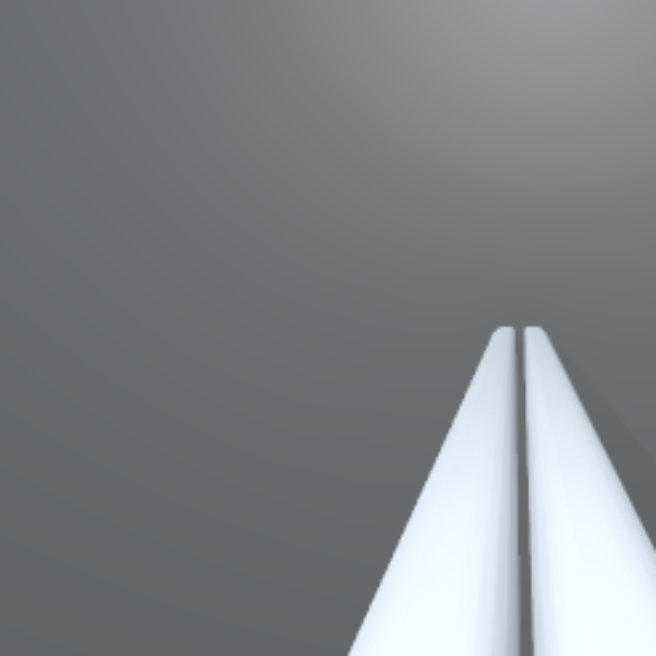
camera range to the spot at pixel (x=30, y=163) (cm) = 10.6
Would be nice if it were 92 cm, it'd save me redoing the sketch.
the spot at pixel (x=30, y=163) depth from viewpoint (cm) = 10.6
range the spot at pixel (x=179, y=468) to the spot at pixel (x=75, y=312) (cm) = 2.8
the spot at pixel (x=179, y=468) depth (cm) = 12.8
